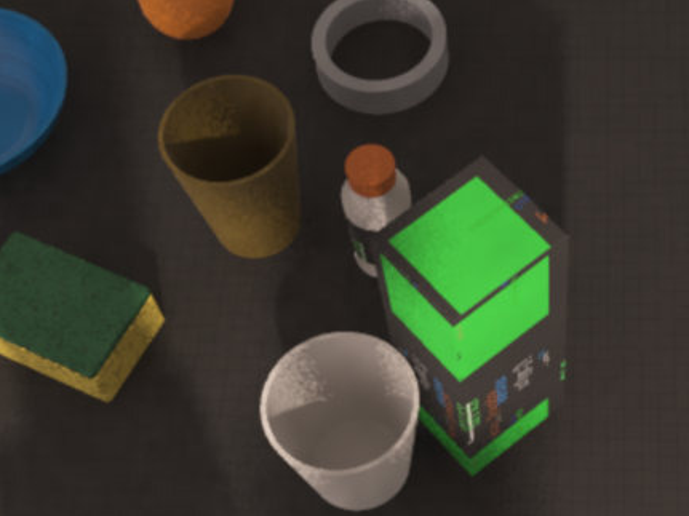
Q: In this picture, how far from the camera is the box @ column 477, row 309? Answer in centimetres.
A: 63.6 cm, roughly.
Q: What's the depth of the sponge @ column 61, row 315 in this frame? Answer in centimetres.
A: It's 82.3 cm away.
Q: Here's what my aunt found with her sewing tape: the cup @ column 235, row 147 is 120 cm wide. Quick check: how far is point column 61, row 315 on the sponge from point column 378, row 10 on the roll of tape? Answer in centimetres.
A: That's roughly 32.6 cm.
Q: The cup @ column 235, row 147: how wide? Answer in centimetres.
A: Roughly 8.1 cm. The 120 cm figure must have the wrong number or unit.
